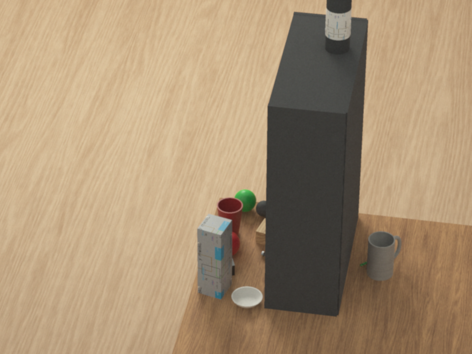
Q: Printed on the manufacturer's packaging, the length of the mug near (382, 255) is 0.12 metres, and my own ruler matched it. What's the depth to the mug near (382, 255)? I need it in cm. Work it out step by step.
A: Real span = 12.0 cm (given)
Edge pixels: (382, 280), (385, 231)
Apparent span = √((385 − 382)² + (280 − 231)²) = 49 px
Focal length ≈ 2040 px
Depth = focal length × real span / apparent span = 2040 × 12.0 / 49 = 499.6 cm
